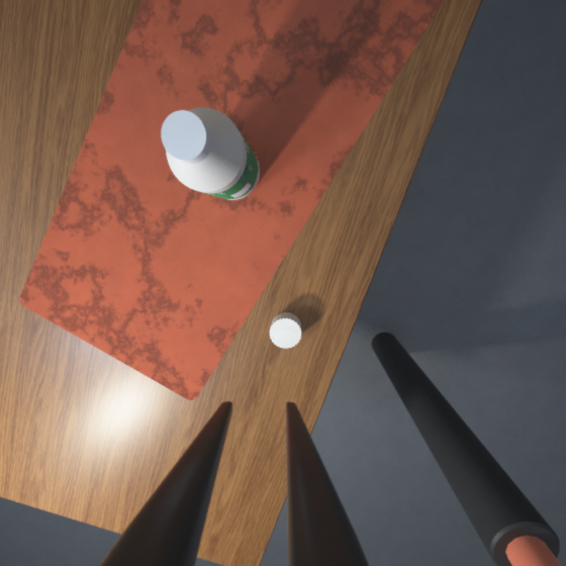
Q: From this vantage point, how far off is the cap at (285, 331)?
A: Roughly 0.341 m.
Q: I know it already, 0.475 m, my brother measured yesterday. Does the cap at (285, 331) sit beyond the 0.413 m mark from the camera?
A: yes
